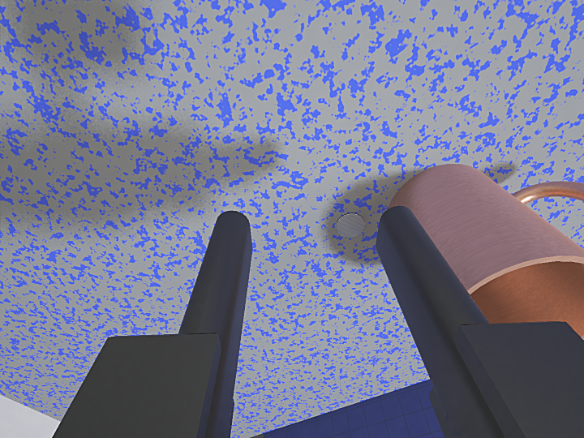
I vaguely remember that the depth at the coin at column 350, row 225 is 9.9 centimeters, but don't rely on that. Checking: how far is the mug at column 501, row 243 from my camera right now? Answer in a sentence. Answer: That's 14.1 centimeters.
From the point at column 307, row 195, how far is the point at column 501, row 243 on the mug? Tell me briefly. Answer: 12.4 centimeters
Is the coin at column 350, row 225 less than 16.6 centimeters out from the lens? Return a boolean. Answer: false
